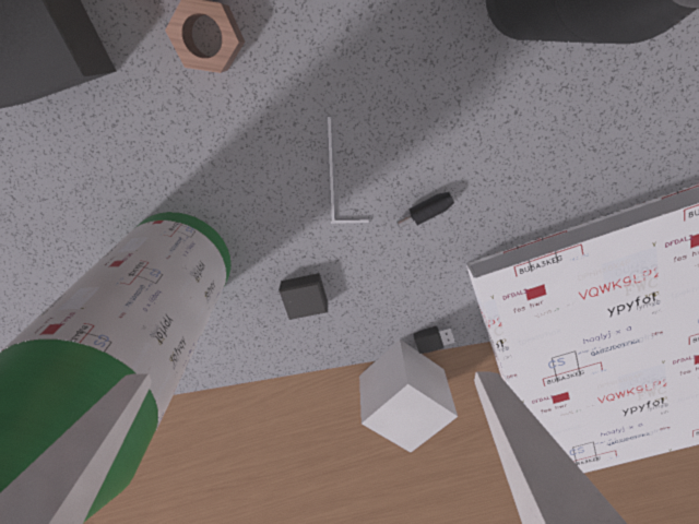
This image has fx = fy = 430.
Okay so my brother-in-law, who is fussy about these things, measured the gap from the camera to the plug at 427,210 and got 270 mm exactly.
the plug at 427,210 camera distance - 270 mm
